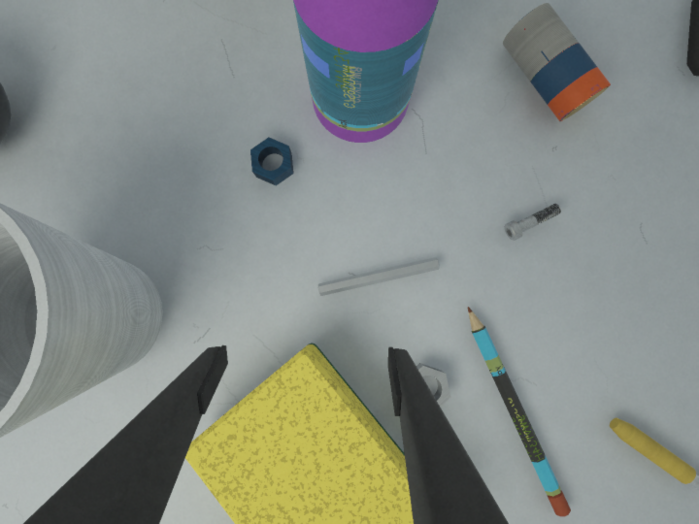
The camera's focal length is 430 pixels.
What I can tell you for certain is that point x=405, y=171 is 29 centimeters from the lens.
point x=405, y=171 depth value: 29 centimeters
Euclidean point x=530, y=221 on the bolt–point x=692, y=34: 17 centimeters
